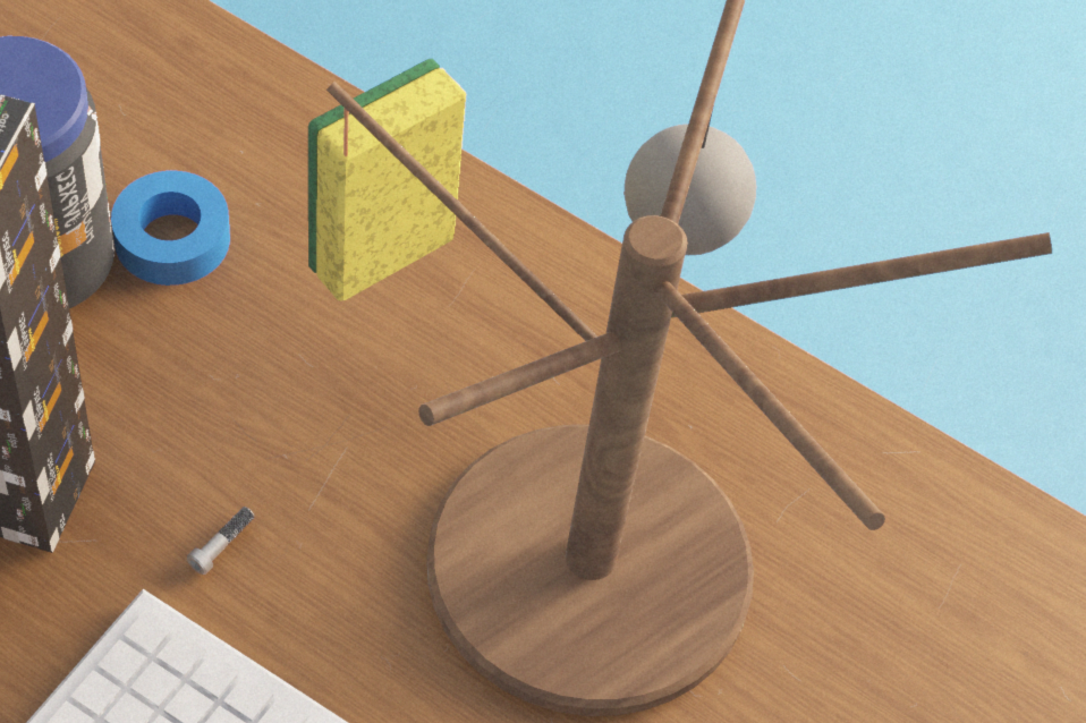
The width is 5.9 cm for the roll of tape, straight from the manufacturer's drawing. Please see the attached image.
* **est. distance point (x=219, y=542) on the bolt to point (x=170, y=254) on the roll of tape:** 16.6 cm.
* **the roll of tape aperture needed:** 5.9 cm.
